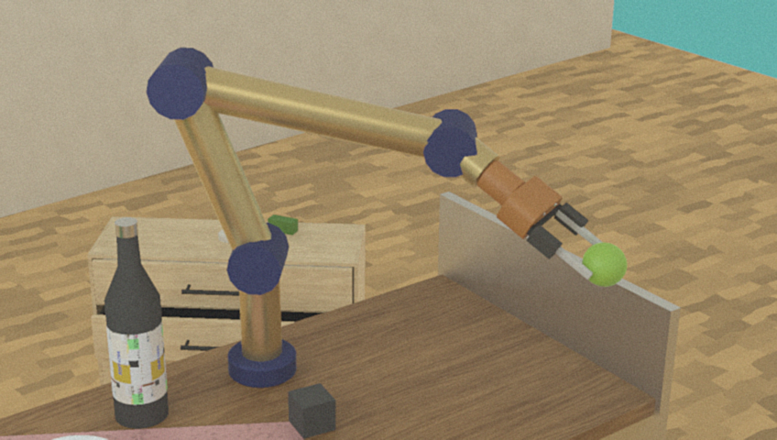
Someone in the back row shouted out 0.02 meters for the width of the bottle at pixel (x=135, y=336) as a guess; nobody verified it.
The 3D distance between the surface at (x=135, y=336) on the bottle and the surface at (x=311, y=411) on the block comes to 0.26 meters.
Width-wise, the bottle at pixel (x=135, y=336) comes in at 0.07 meters.
